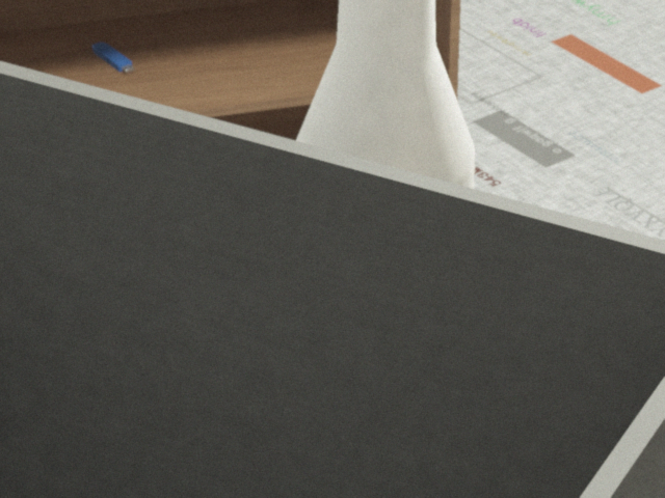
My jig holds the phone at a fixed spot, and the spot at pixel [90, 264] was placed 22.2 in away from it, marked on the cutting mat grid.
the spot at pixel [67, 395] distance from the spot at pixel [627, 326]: 6.1 in
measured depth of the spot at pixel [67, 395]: 23.2 in
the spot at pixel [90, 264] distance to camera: 22.2 in
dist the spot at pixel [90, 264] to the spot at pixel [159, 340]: 0.9 in
